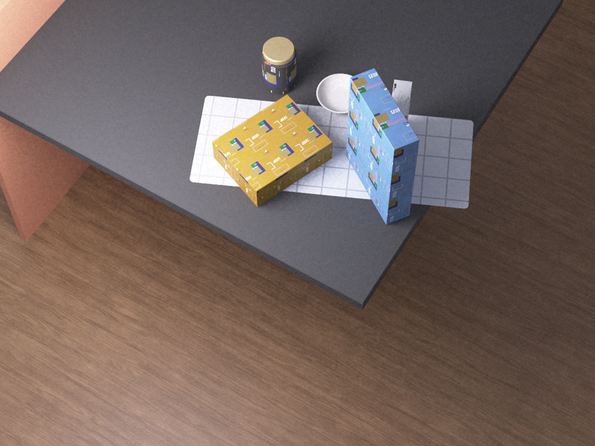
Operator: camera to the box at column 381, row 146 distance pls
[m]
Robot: 2.6 meters
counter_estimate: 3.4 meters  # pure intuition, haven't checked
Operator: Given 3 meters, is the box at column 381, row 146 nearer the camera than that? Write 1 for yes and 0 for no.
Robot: 1
